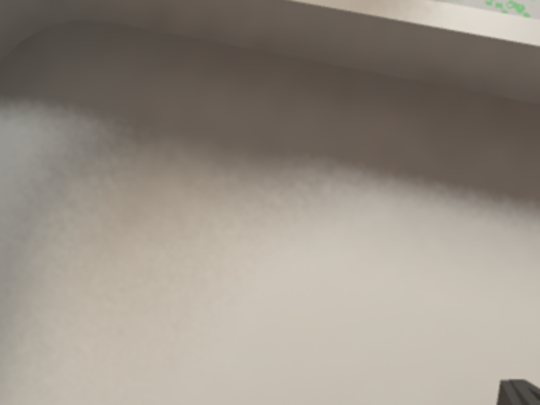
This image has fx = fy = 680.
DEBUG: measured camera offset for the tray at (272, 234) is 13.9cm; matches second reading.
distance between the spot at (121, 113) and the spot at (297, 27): 4.2cm
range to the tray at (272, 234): 13.9cm
